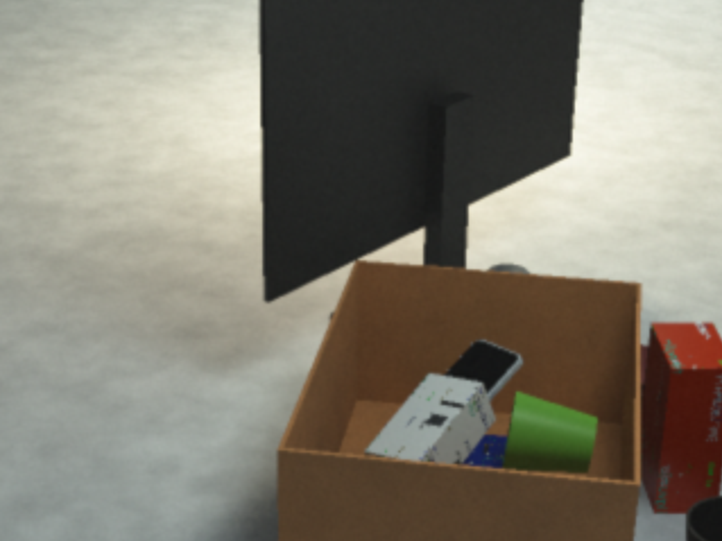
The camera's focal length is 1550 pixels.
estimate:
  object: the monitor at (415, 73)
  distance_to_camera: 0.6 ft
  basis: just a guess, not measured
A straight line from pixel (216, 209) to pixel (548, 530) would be 3.5 ft long.
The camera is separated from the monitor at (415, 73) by 5.8 ft.
